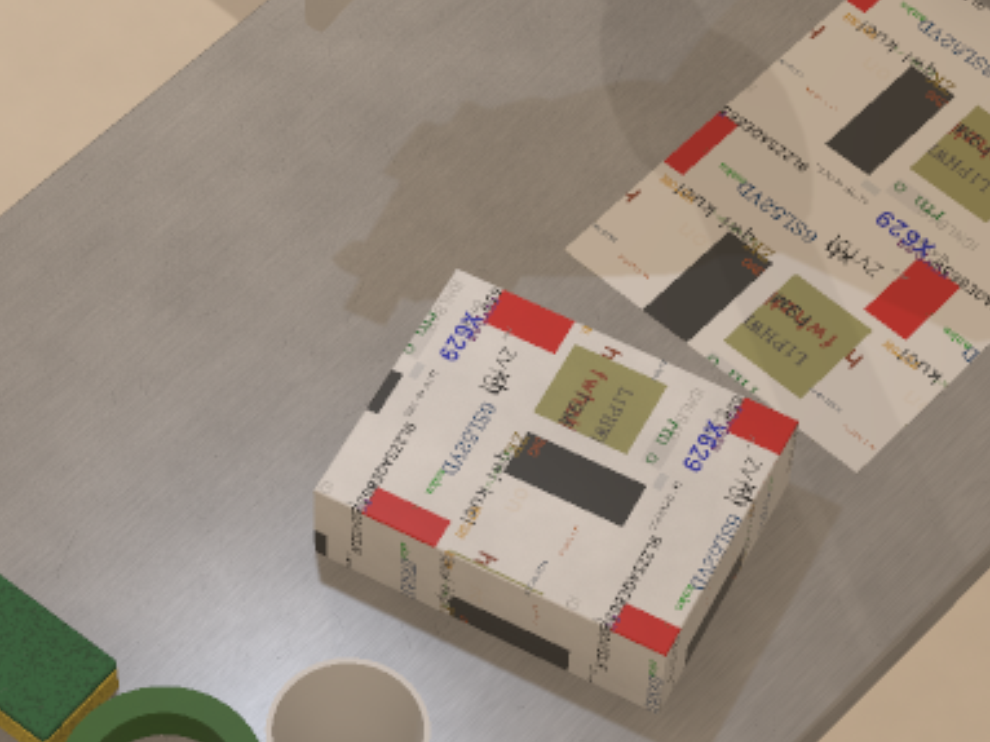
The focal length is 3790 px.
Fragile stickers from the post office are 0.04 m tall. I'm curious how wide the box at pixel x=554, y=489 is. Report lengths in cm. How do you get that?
Distance ≈ 194.8 cm
Opposite edges: (374, 399), (738, 572)
Apparent span = √((738 − 374)² + (572 − 399)²) = 403 px
True span = distance × apparent span ÷ focal length = 194.8 × 403 ÷ 3790 = 20.7 cm
